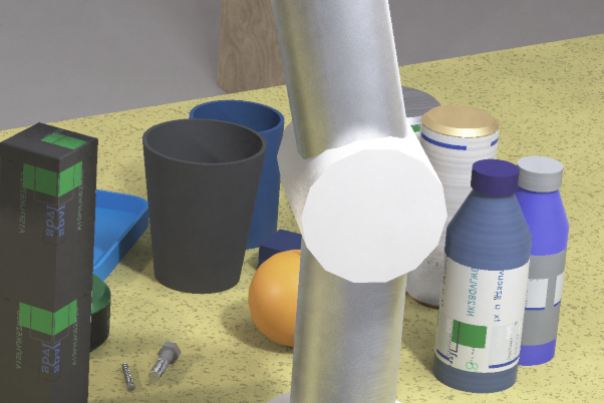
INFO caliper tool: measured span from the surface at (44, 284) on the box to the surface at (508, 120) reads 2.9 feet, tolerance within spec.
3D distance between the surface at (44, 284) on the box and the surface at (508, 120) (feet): 2.9
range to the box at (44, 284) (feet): 6.6
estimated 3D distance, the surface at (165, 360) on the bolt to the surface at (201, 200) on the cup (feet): 0.6
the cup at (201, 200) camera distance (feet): 7.6
